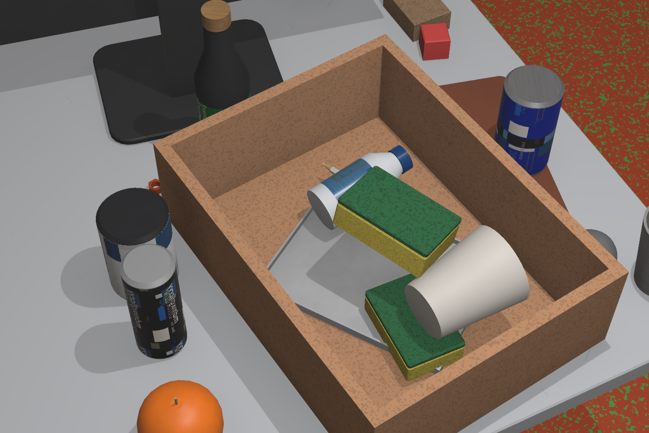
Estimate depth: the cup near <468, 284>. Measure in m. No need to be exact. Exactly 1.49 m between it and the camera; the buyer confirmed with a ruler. 1.49 m
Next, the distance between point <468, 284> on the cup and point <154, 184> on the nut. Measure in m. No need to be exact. 0.54 m
